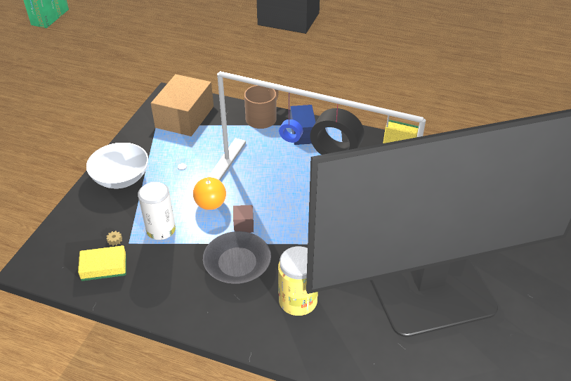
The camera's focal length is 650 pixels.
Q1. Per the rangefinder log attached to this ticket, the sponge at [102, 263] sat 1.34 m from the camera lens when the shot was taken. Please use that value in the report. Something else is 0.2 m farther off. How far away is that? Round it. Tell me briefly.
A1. That would be 1.54 m.

